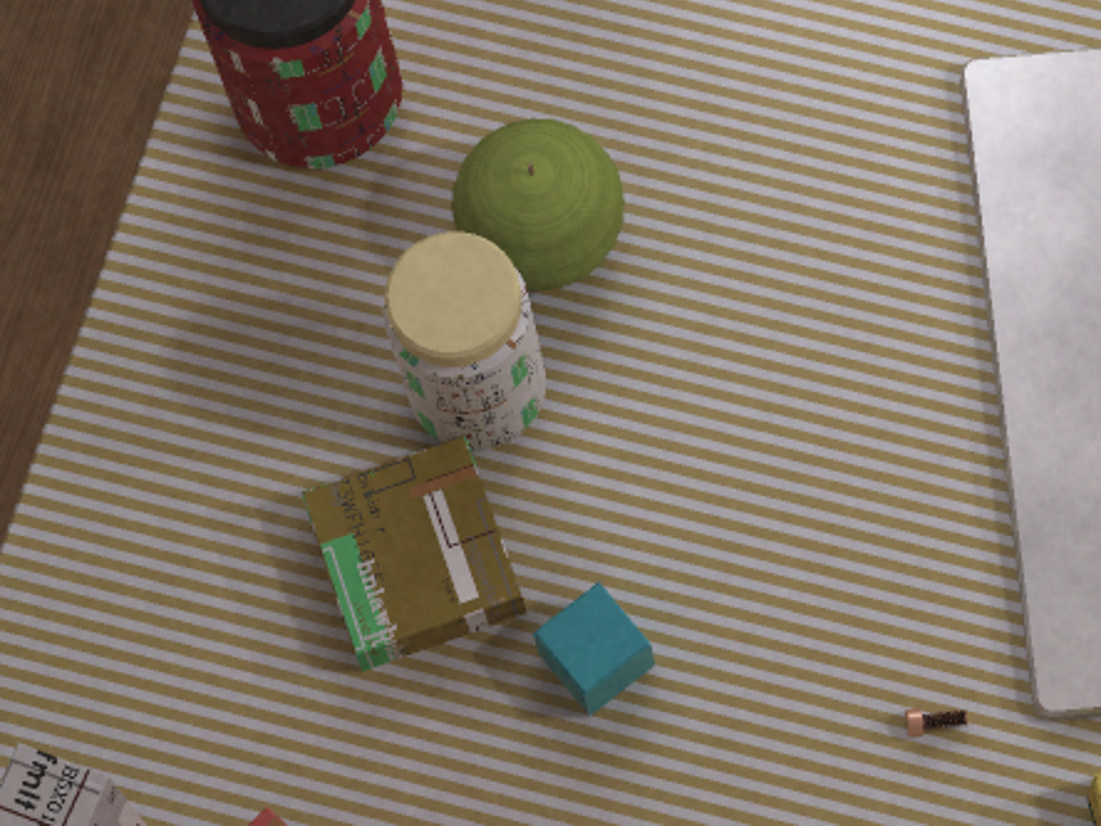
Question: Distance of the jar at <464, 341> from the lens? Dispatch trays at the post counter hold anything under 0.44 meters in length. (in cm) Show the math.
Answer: Real span ≈ 6.1 cm
Edge pixels: (396, 357), (533, 323)
Apparent span = √((533 − 396)² + (357 − 323)²) = 141 px
Focal length ≈ 3690 px
Depth = focal length × real span / apparent span = 3690 × 6.1 / 141 = 159.6 cm
